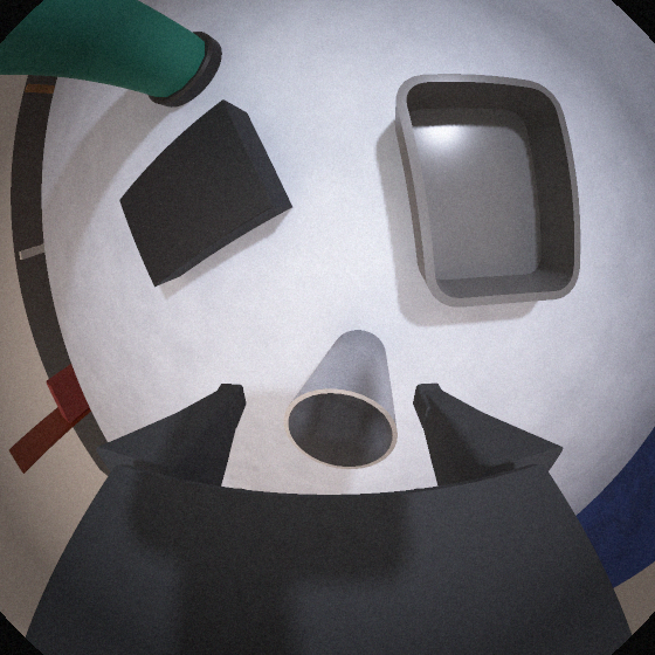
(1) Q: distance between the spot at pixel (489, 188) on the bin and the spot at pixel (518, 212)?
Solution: 3.1 cm
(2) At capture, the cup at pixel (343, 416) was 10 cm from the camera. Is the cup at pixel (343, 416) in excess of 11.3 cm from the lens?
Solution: No
